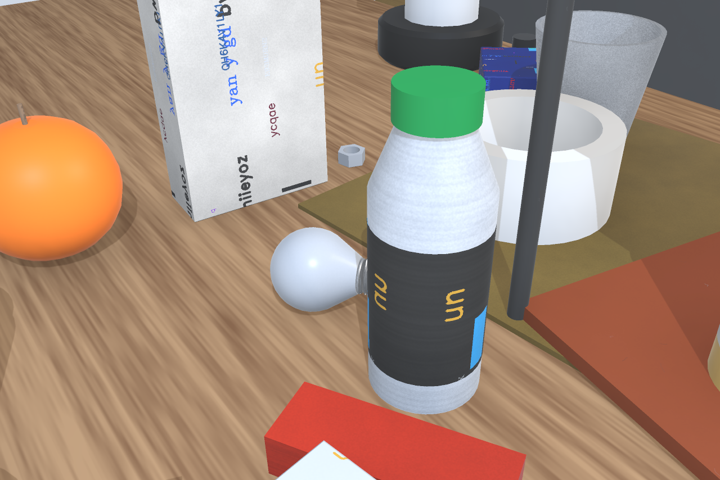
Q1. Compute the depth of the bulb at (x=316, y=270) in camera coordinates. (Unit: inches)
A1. Looks like 11.8 inches.

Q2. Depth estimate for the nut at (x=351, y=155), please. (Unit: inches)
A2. 17.5 inches.

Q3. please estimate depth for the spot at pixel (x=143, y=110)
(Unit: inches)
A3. Looks like 21 inches.

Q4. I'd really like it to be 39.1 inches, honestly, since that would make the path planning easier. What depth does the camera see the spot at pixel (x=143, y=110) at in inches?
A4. Approximately 21 inches.

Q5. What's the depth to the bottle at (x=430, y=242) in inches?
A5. Close to 8.9 inches.

